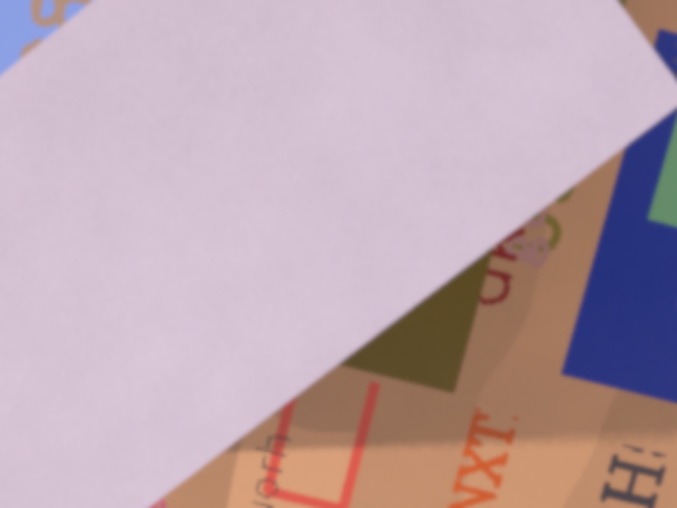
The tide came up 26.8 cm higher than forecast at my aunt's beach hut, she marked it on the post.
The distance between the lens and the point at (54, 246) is 17.3 cm.
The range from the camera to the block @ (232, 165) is 16.9 cm.
